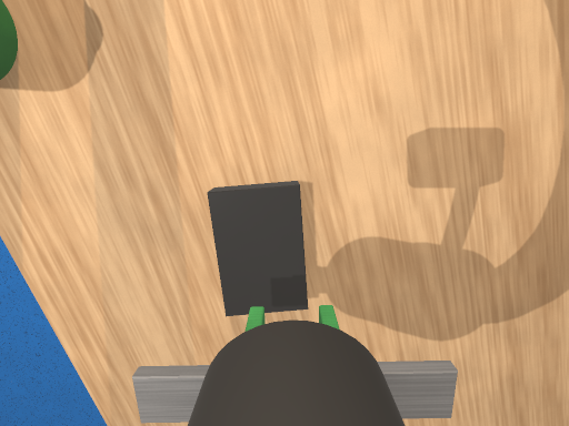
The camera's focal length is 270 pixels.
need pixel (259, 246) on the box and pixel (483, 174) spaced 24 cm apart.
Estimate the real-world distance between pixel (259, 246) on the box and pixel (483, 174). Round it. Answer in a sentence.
The distance is about 19 cm.
